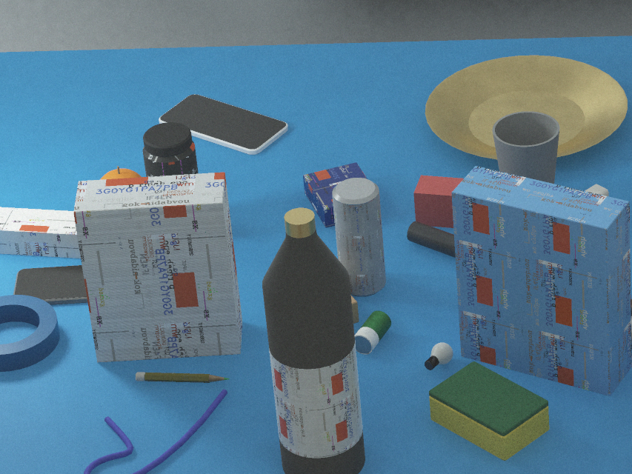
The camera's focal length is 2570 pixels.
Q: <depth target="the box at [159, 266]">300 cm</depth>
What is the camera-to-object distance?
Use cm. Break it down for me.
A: Depth = 300.0 cm (as stated)
No estimate is needed, so the answer is 300.0 cm.
